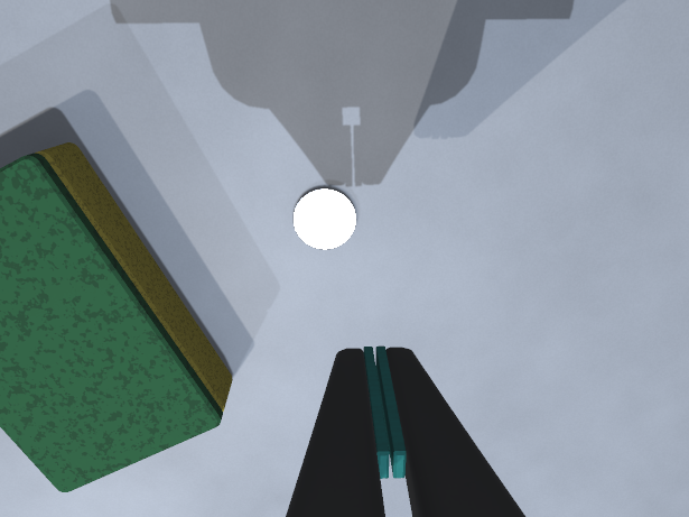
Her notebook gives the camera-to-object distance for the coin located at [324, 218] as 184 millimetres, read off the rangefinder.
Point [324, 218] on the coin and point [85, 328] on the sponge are 87 millimetres apart.
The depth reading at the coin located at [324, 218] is 184 millimetres.
